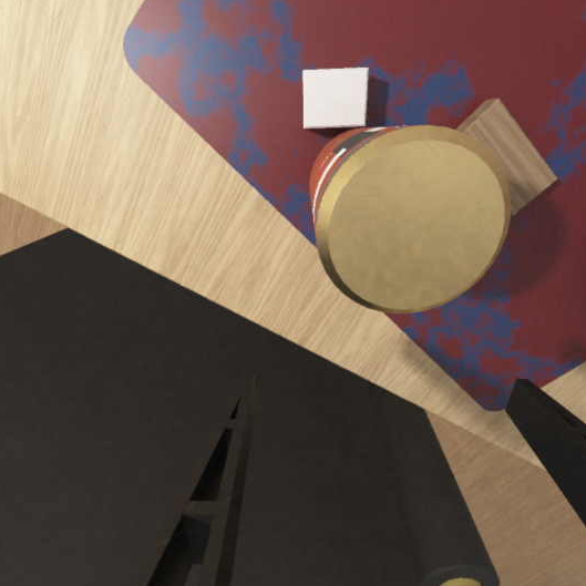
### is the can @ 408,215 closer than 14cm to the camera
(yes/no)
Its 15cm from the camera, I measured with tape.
No

